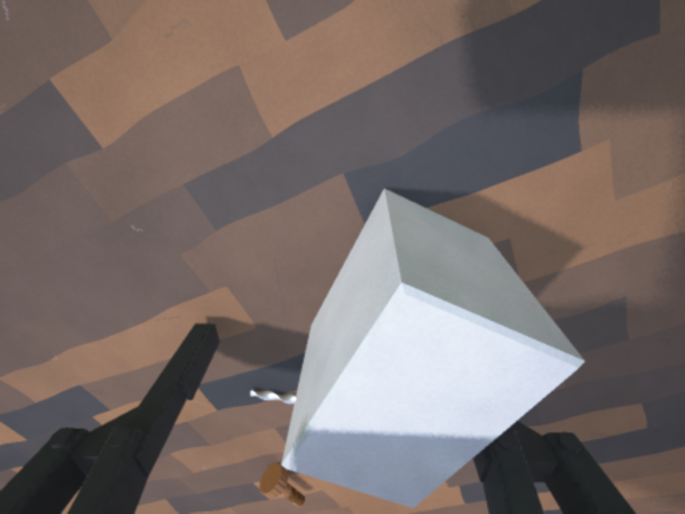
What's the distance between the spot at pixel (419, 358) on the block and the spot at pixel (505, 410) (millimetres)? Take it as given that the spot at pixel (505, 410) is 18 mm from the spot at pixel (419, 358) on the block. Based on your figure, 18 mm.
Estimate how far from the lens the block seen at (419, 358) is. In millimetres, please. The depth is 47 mm.
